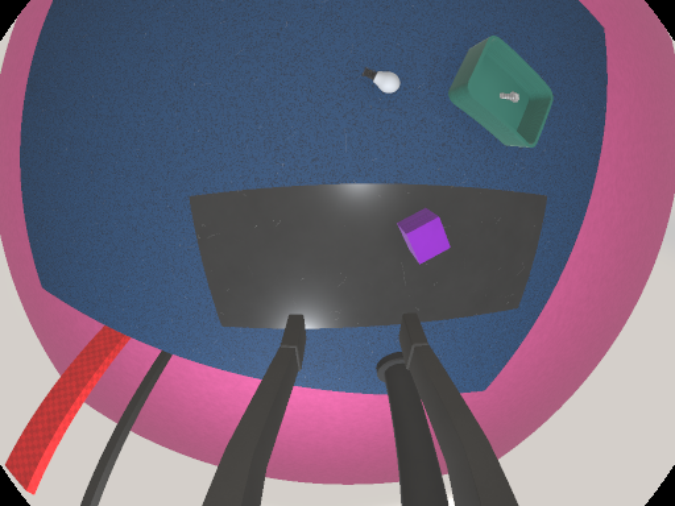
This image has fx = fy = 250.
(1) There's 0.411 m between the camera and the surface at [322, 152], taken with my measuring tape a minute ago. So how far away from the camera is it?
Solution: Using the given value, 0.411 m.
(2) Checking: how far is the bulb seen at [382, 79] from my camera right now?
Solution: The camera is 0.33 m from the bulb seen at [382, 79].
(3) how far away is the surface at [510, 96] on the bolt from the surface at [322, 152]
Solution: I get 0.405 m.
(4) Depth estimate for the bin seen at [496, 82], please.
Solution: The depth is 0.343 m.
